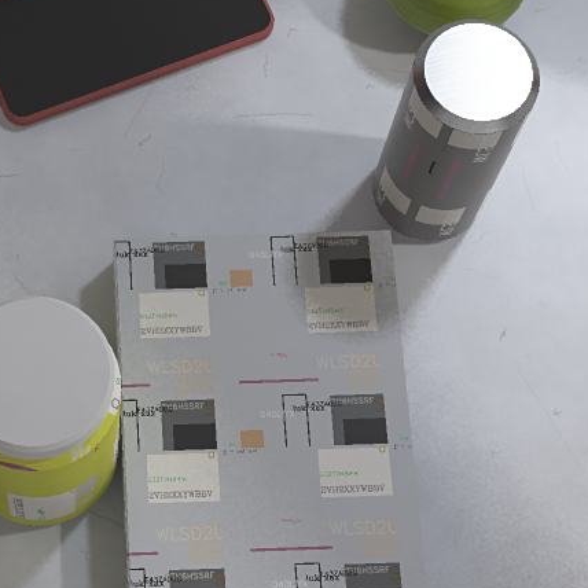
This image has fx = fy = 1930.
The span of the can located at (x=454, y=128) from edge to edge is 51 millimetres.
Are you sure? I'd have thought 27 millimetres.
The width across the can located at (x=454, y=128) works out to 51 millimetres.
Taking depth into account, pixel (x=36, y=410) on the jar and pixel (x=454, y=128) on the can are 209 millimetres apart.
